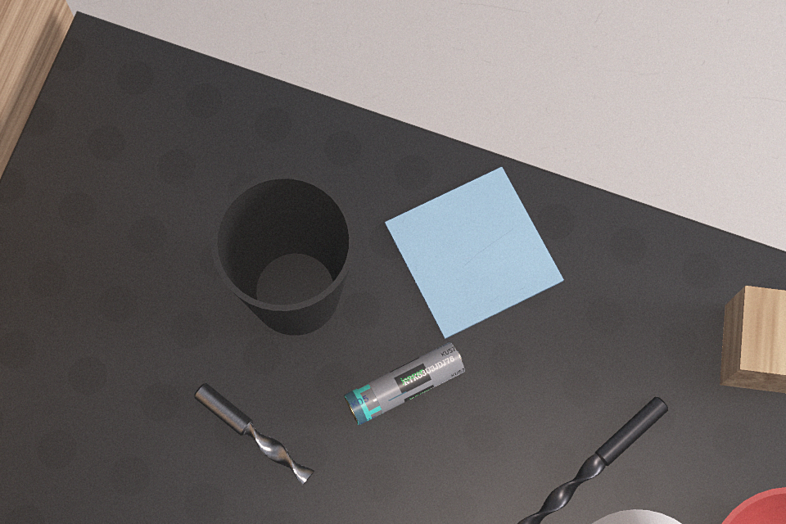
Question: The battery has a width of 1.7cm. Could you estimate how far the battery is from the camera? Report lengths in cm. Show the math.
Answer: Physical size ≈ 1.7 cm (from the question)
Endpoints: (398, 368), (412, 397)
Apparent size = √((412 − 398)² + (397 − 368)²) = 32 px
Focal length ≈ 1410 px
Distance = focal length × physical size ÷ apparent size = 1410 × 1.7 ÷ 32 = 74.9 cm
